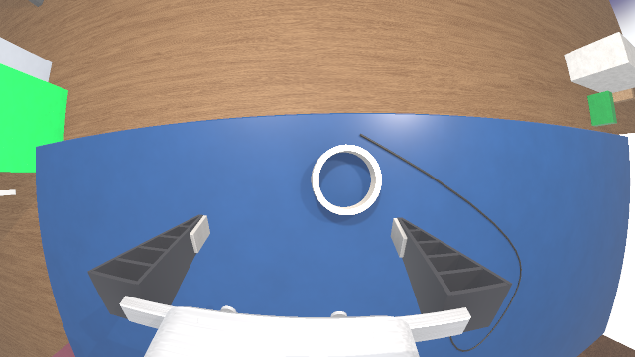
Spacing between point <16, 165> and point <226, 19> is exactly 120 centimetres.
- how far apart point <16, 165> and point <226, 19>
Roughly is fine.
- 120 centimetres
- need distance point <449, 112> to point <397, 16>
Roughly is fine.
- 54 centimetres
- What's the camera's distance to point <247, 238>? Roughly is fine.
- 31 centimetres
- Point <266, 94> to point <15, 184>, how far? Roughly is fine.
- 176 centimetres
